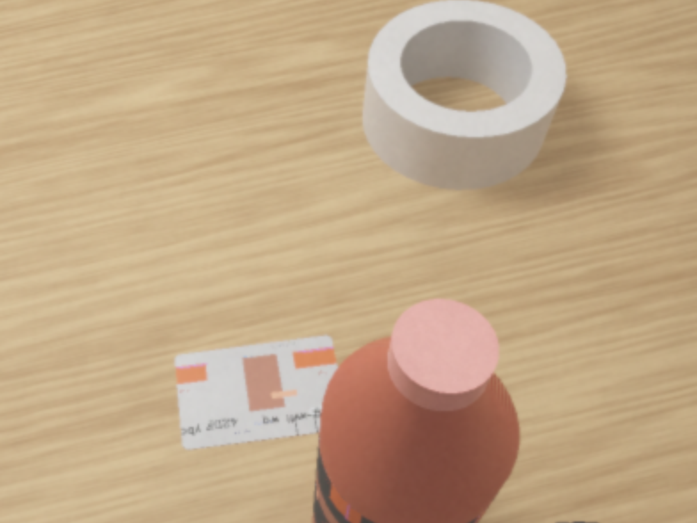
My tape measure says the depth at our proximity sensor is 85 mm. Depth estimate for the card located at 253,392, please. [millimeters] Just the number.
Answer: 435
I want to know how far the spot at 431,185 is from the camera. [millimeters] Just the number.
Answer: 516
